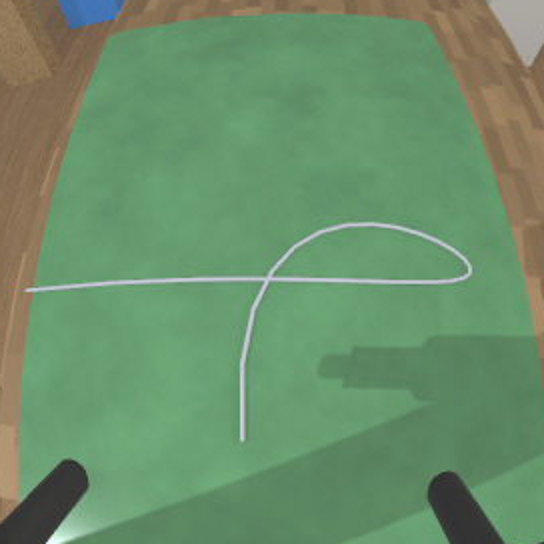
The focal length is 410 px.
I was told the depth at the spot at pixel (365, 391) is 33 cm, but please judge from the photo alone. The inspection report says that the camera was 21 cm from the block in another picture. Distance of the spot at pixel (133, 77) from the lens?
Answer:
about 37.6 cm
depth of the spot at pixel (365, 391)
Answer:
about 24.5 cm
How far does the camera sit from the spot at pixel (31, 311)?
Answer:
about 27.5 cm
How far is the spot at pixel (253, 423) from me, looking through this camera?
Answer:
about 23.9 cm
